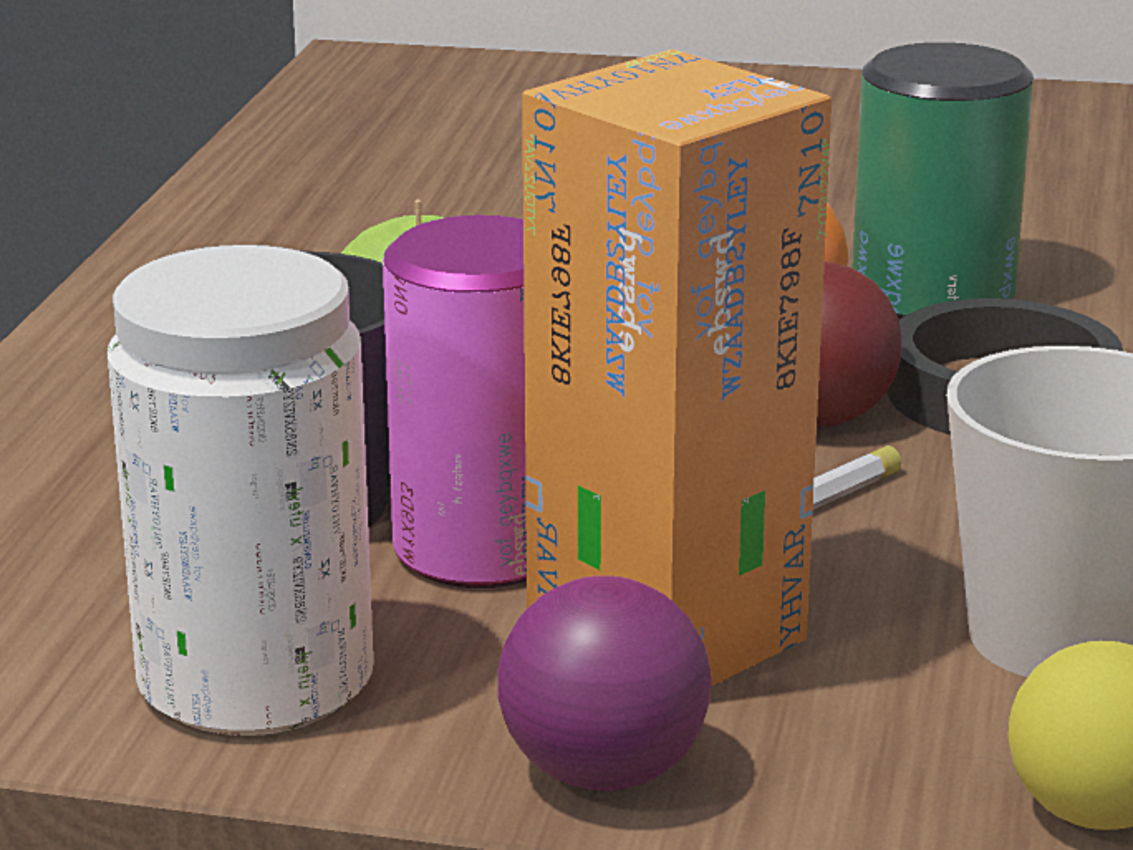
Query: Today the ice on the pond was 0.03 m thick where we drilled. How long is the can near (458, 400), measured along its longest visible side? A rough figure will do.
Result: Approximately 0.13 m.
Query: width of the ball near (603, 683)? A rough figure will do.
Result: Approximately 0.06 m.
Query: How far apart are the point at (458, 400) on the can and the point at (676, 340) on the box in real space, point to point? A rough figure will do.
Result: Approximately 0.12 m.
